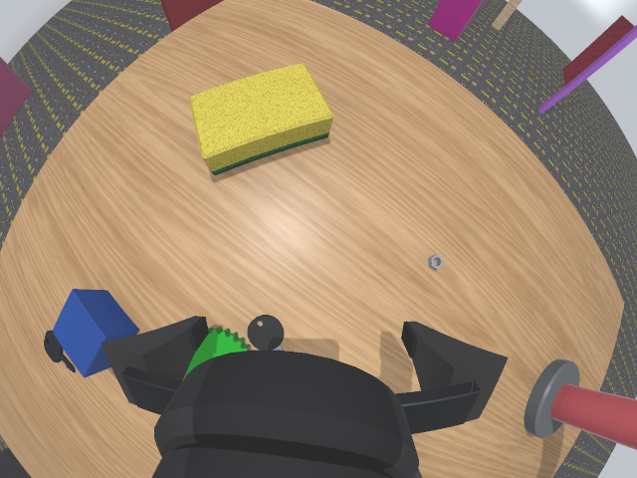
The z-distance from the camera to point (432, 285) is 18 cm.
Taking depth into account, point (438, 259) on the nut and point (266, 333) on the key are 13 cm apart.
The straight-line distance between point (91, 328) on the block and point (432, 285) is 23 cm.
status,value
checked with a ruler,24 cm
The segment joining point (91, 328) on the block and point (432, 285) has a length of 24 cm.
